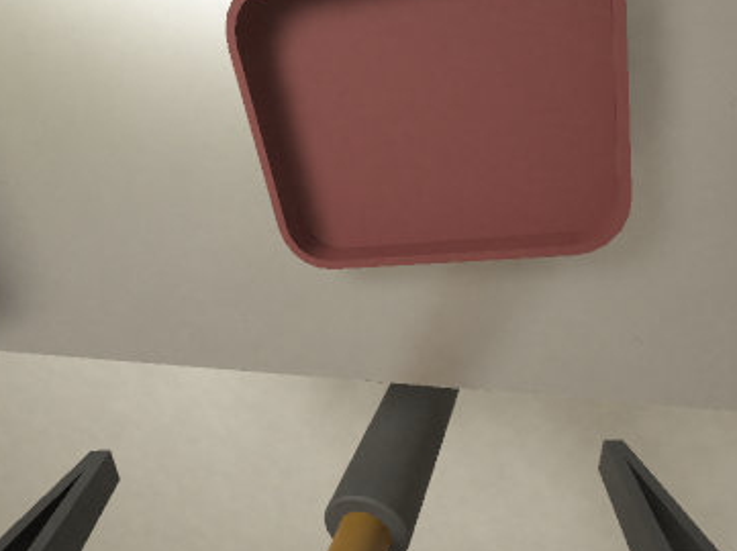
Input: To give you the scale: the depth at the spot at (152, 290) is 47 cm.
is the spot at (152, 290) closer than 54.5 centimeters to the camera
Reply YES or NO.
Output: YES.
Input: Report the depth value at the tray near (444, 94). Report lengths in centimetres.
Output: Around 32 centimeters.
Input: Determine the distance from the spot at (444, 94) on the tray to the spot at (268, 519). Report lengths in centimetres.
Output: Around 144.5 centimeters.
